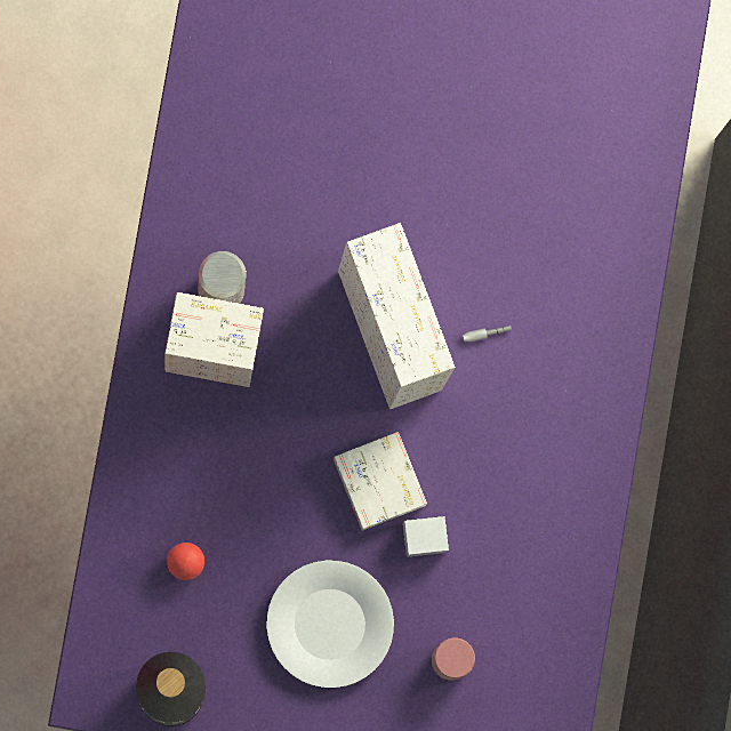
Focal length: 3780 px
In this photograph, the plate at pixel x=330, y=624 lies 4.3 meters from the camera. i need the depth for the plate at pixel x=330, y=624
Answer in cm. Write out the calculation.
Distance from the camera = 430.0 cm (as stated)
There's nothing to calculate: the depth is 430.0 cm.
